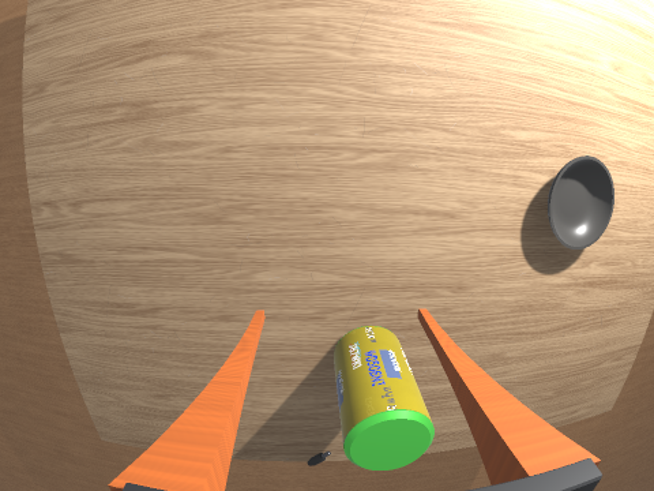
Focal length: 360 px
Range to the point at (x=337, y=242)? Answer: 12 inches
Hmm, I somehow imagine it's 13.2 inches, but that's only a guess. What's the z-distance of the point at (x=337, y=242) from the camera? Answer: 12 inches
